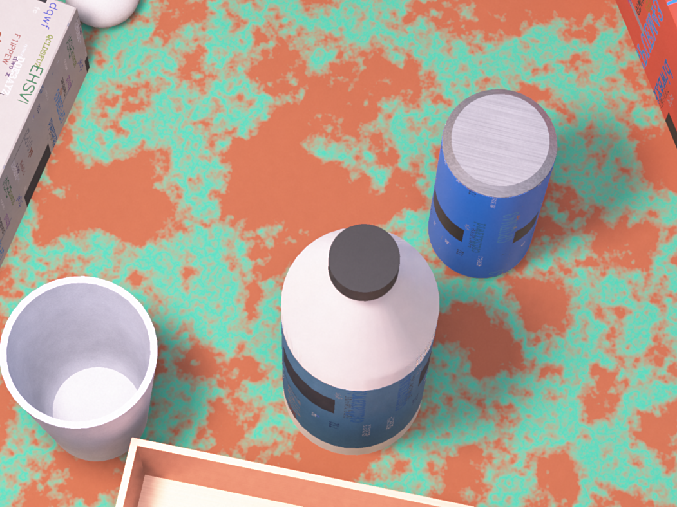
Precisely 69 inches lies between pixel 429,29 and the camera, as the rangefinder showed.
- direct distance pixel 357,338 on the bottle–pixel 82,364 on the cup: 11.3 inches
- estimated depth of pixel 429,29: 69 inches
